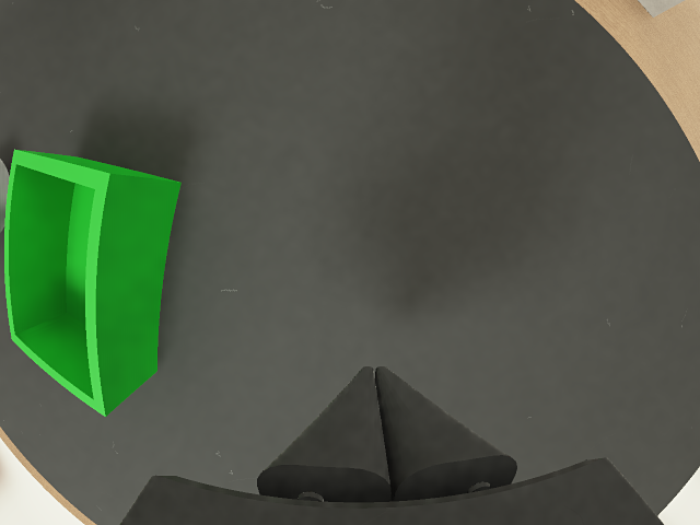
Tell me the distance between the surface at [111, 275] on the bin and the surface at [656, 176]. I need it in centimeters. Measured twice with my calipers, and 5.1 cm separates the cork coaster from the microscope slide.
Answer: 34.6
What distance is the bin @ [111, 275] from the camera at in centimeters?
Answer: 10.5
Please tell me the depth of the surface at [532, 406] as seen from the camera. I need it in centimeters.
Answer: 16.4
